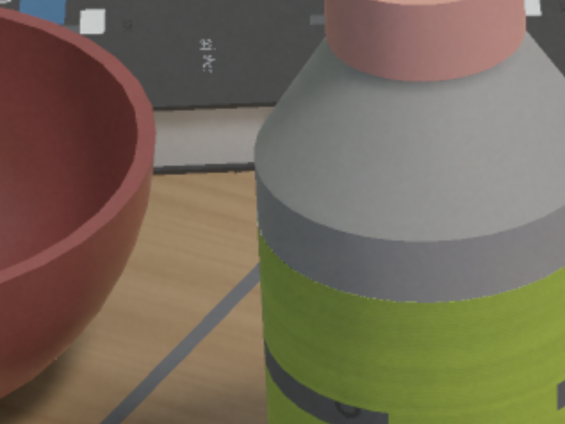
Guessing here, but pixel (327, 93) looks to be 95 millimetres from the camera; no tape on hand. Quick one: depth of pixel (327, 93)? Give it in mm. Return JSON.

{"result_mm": 681}

